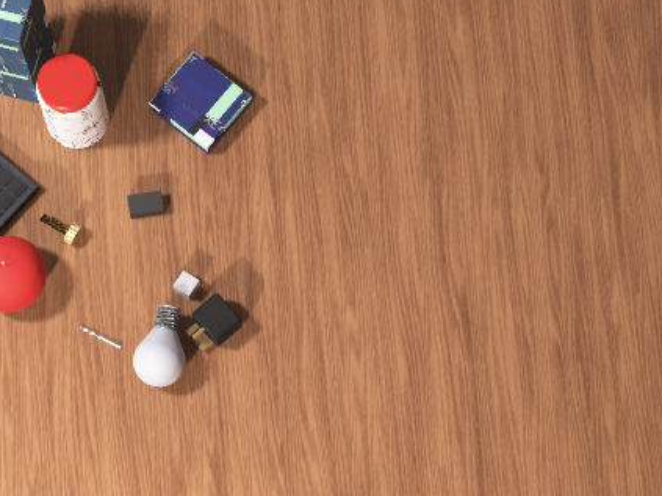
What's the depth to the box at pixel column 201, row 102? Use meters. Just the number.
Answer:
3.29
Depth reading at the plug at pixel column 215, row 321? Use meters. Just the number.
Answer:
3.21
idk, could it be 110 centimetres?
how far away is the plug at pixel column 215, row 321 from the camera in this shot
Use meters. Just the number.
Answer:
3.21
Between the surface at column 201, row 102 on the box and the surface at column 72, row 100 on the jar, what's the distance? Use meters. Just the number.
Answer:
0.17
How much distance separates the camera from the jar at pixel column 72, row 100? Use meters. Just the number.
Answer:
3.17
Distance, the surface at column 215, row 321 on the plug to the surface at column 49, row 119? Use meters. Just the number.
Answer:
0.28
